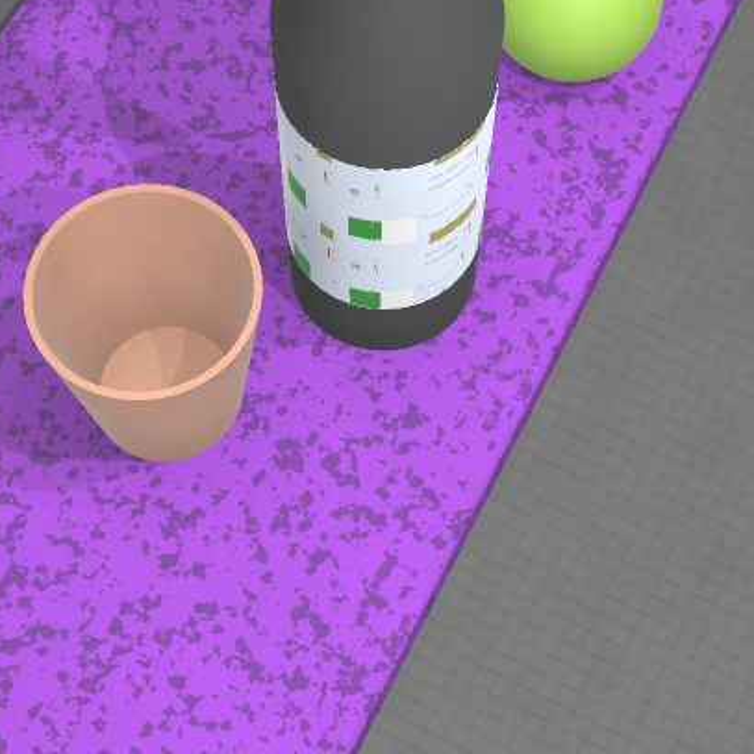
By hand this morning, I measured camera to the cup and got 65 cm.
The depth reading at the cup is 65 cm.
